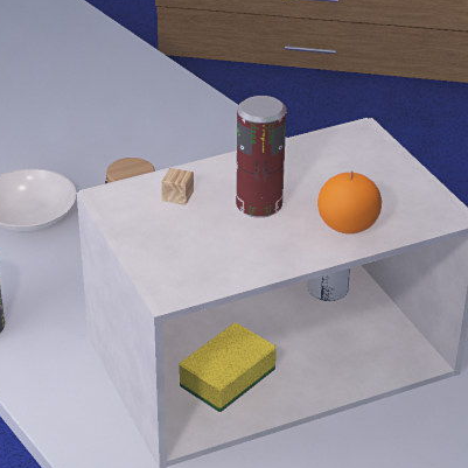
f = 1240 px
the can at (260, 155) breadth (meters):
0.05
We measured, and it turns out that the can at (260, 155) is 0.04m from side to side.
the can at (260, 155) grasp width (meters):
0.04
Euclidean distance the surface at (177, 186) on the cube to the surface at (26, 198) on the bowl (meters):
0.37
